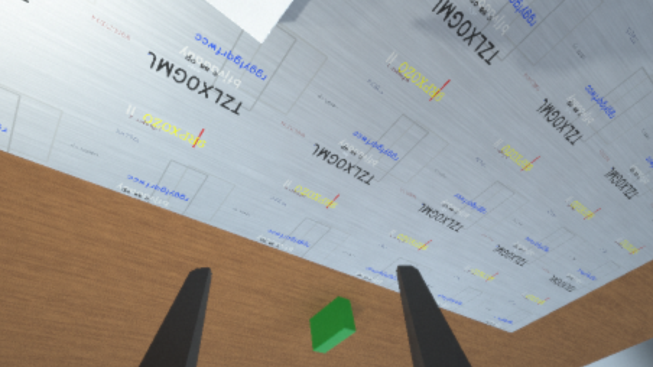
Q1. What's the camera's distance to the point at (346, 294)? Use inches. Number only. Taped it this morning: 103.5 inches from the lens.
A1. 103.5

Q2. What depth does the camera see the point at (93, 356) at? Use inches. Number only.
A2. 107.6

